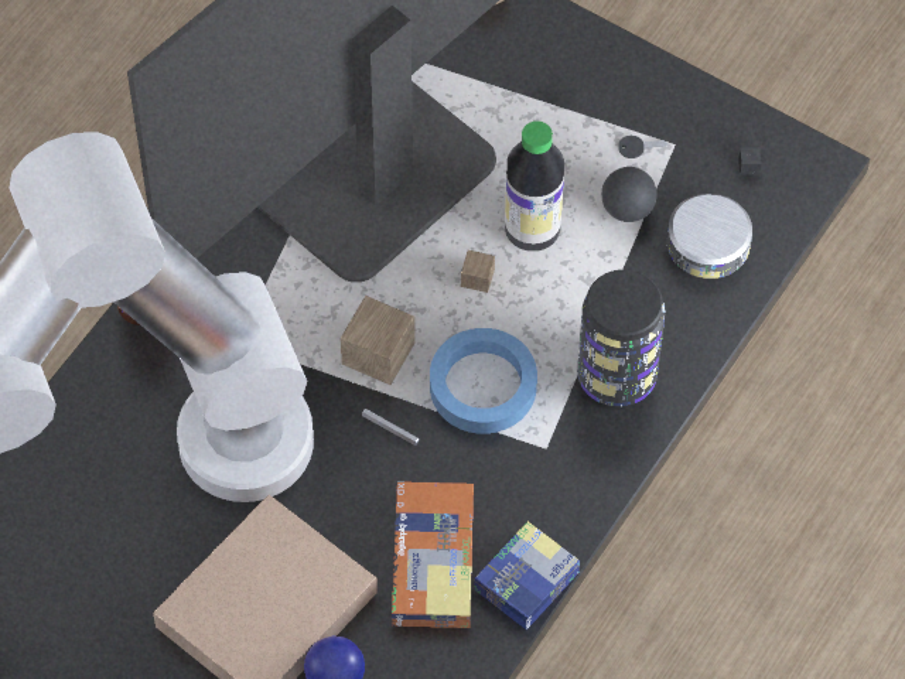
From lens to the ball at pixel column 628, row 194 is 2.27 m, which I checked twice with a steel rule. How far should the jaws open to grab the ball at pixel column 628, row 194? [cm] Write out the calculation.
Depth = 227.0 cm (given)
Edge pixels: (601, 194), (656, 194)
Apparent size = 656 − 601 = 55 px
Focal length ≈ 3090 px
Actual size = depth × apparent size / focal length = 227.0 × 55 / 3090 = 4.0 cm
